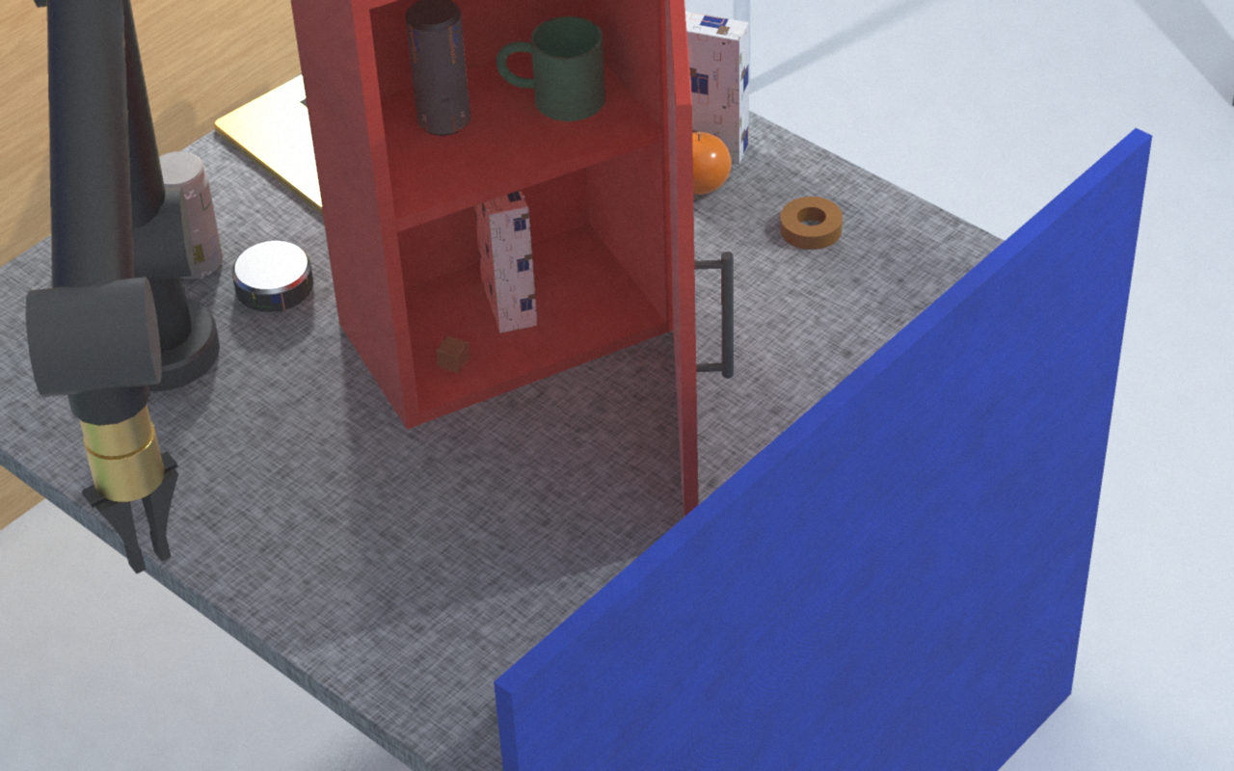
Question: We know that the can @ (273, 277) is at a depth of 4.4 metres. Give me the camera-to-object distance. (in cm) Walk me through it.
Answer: Distance from the camera = 440.0 cm (given)
So the depth is 440.0 cm.
